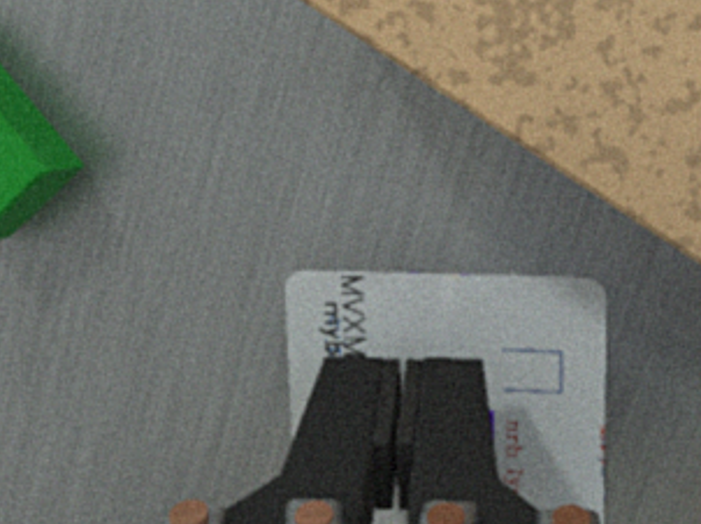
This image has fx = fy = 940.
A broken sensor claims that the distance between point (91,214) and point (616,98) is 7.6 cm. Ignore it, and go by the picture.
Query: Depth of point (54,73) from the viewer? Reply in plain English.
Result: 16.8 cm.
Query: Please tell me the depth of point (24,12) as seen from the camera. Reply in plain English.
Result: Its depth is about 16.8 cm.
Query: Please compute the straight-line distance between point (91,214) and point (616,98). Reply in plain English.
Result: approx 9.9 cm
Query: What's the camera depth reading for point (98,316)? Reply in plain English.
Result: That's 17.5 cm.
